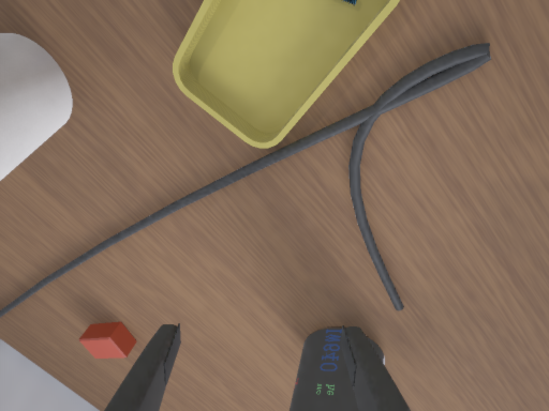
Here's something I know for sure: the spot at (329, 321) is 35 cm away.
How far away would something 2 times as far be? 70 cm
